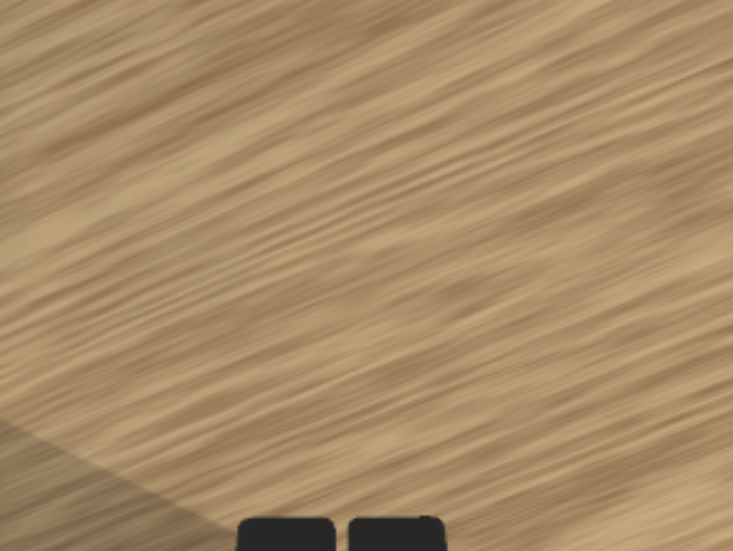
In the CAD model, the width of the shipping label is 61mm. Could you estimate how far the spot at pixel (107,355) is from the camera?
323mm
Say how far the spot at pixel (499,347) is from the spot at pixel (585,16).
84mm
